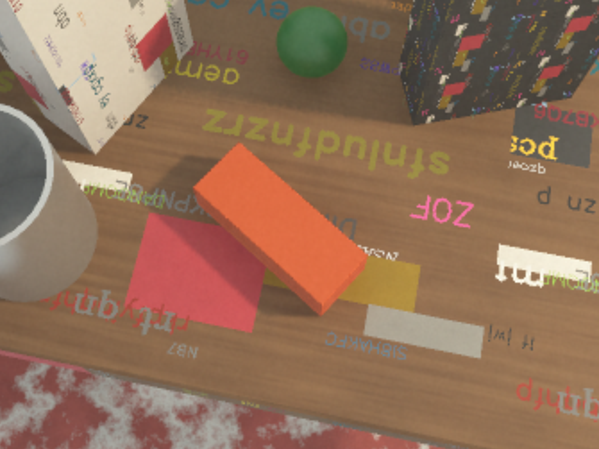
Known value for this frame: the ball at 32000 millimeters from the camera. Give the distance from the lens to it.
32000 millimeters can't be right. It looks like about 500 millimeters.
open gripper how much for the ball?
38 millimeters
